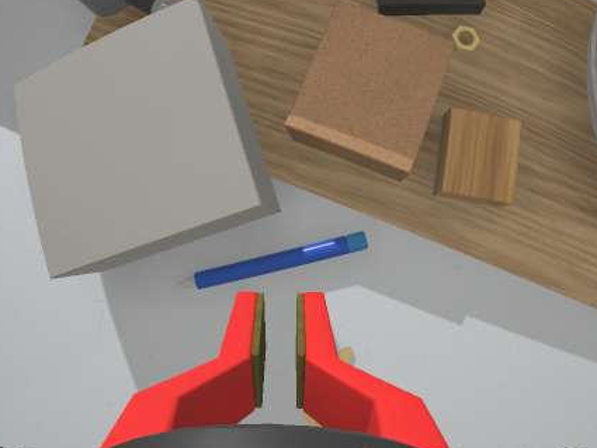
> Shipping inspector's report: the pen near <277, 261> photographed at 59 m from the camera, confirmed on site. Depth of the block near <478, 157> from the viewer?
0.227 m
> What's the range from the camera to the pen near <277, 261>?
That 59 m doesn't fit this picture. I'd estimate 0.255 m.
